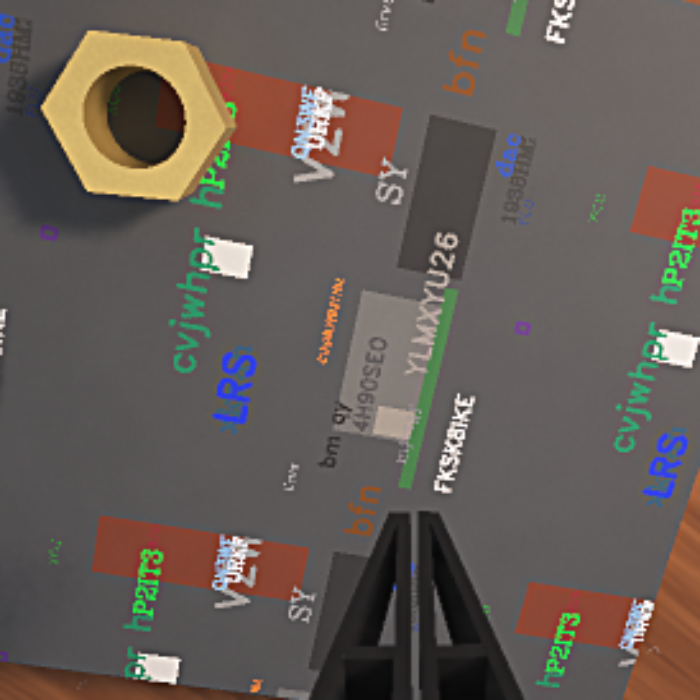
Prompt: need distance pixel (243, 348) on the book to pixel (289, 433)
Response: 2 centimetres

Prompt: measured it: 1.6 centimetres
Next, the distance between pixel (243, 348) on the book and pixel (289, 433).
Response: 1.6 centimetres

